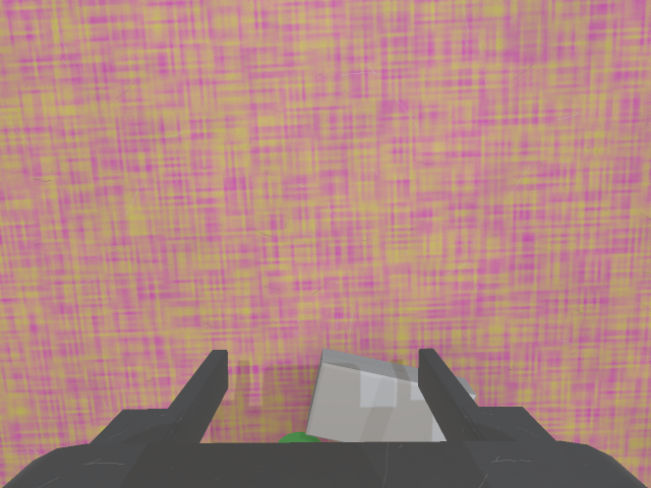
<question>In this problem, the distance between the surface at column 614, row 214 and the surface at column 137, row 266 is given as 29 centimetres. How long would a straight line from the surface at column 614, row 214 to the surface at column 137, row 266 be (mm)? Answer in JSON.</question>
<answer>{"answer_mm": 290}</answer>
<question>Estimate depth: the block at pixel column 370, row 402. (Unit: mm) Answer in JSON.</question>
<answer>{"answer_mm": 237}</answer>
